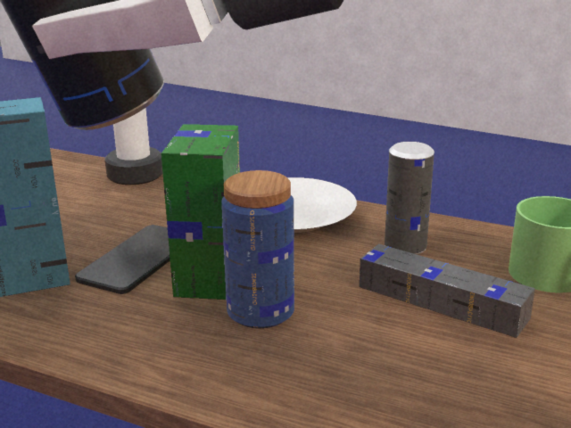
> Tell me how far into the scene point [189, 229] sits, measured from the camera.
31.5 inches.
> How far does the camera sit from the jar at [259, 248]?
28.9 inches.
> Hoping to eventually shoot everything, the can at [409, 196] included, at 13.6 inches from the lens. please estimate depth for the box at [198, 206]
31 inches.
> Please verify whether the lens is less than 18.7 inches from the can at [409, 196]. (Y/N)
N.
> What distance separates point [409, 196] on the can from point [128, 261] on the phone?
13.6 inches.
